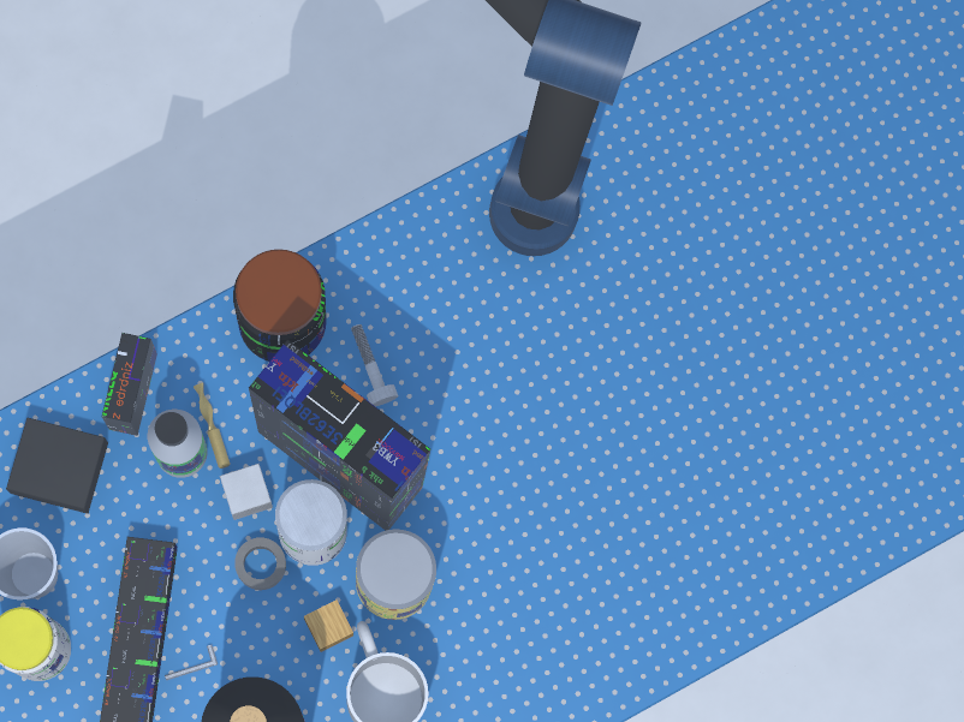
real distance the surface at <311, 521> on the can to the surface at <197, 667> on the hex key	0.2m
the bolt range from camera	2.1m
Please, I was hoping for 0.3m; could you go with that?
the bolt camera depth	2.1m
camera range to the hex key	2.1m
